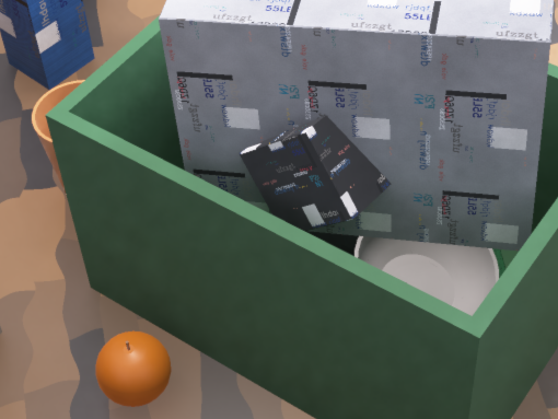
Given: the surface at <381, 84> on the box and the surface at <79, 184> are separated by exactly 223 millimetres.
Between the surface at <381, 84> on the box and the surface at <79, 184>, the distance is 223 millimetres.
